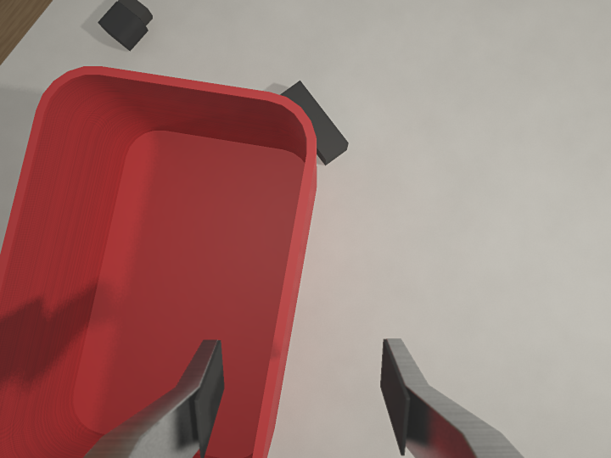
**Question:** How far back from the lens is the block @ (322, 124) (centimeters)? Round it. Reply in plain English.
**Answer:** About 27 cm from the camera.

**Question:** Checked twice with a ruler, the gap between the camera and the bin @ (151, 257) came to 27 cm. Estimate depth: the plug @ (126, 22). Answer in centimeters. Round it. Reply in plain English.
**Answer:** It's 27 cm away.

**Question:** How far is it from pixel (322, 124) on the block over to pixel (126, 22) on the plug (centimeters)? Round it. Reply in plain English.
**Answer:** It comes to 17 cm.

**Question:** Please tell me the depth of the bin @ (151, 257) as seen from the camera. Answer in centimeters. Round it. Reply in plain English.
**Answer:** The camera is 27 cm from the bin @ (151, 257).

